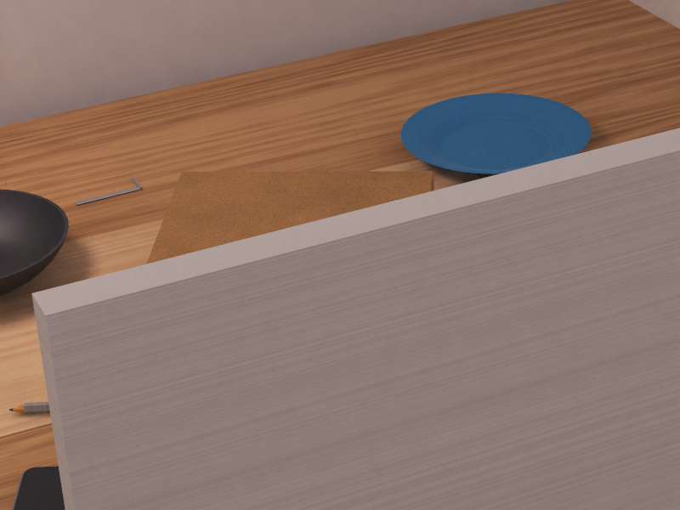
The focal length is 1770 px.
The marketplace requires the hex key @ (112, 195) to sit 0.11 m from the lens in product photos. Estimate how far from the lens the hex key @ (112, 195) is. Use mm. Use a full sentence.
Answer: Along the camera's viewing axis, the hex key @ (112, 195) is 1613 mm out.
